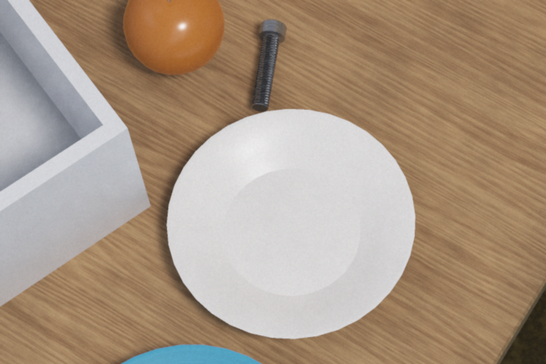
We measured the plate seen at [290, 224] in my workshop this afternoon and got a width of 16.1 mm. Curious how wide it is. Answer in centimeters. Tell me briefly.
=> Roughly 16.1 centimetres. The 16.1 mm figure must have the wrong number or unit.
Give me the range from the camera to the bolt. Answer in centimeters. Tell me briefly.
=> That's 105.9 centimetres.
